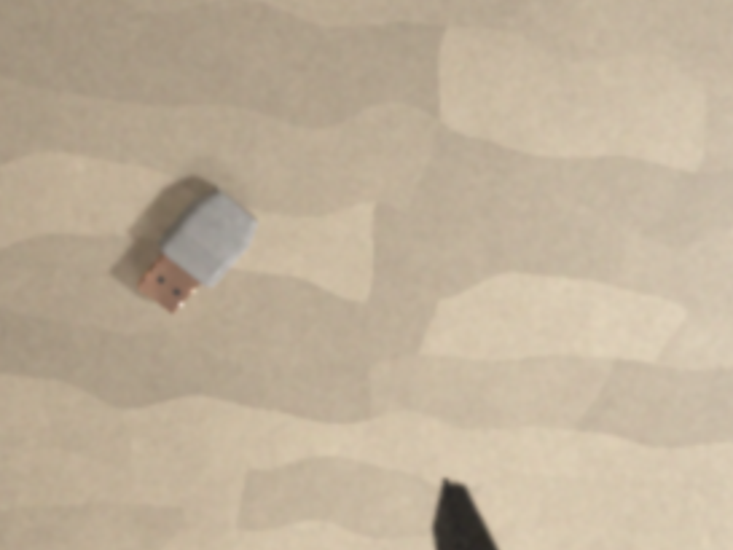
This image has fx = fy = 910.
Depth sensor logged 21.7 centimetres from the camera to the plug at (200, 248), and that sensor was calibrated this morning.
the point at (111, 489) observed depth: 24.5 centimetres
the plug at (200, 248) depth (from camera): 21.7 centimetres
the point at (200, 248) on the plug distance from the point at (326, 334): 4.3 centimetres
